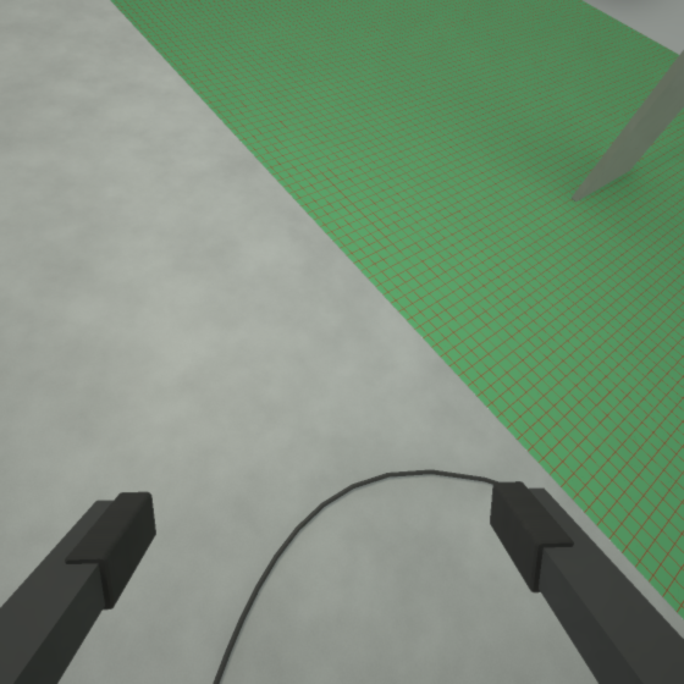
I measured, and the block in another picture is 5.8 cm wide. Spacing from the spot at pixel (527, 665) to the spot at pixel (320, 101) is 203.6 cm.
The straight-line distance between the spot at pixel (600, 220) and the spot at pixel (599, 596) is 197.6 cm.
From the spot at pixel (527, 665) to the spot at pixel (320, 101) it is 203.6 cm.
